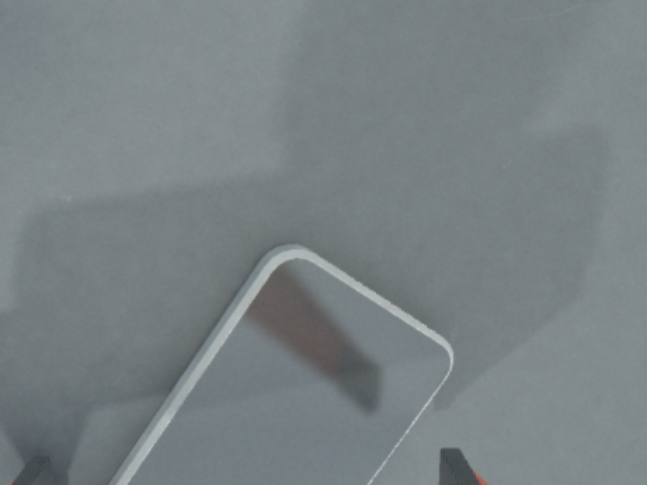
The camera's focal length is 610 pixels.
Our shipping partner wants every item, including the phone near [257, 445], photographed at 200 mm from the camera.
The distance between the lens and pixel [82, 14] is 136 mm.
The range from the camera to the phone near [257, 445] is 172 mm.
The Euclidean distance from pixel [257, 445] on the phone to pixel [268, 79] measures 101 mm.
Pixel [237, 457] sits 171 mm from the camera.
